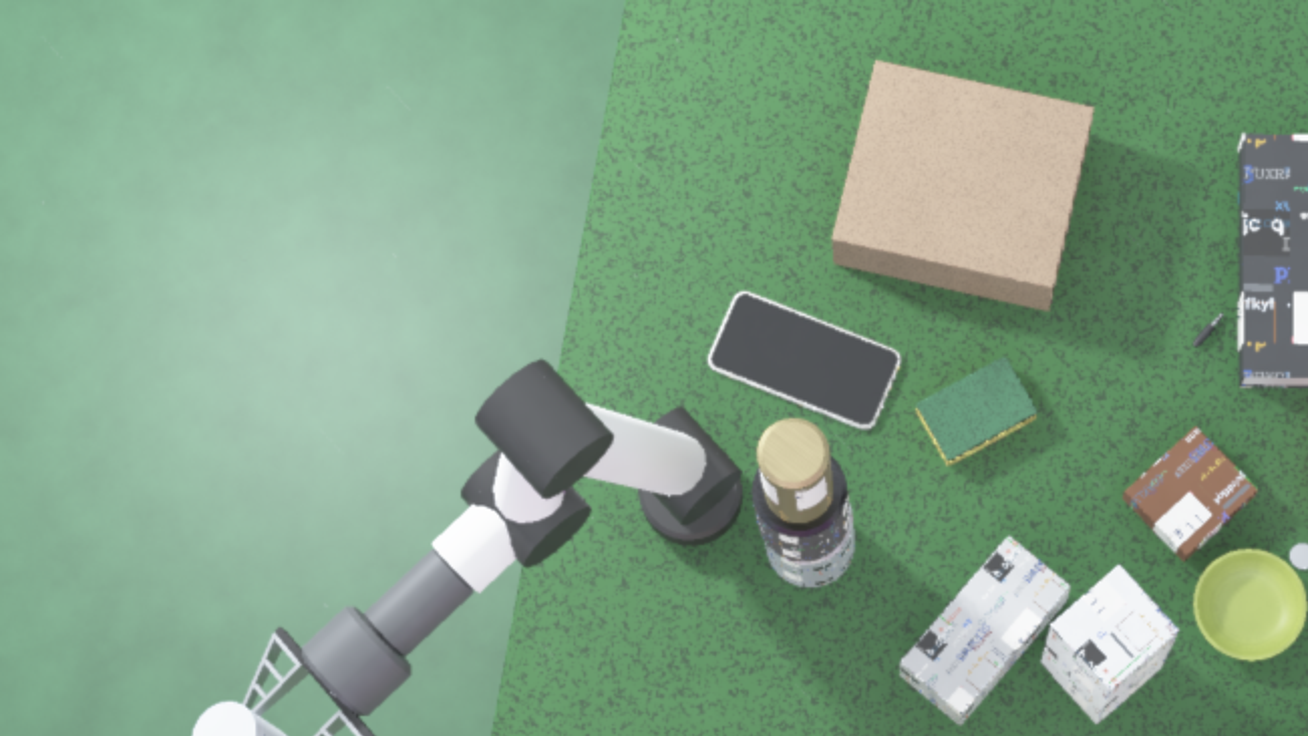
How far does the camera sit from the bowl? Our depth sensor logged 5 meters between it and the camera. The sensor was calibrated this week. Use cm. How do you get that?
Distance from the camera ≈ 500.0 cm (your figure)
There's nothing to calculate: the depth is 500.0 cm.
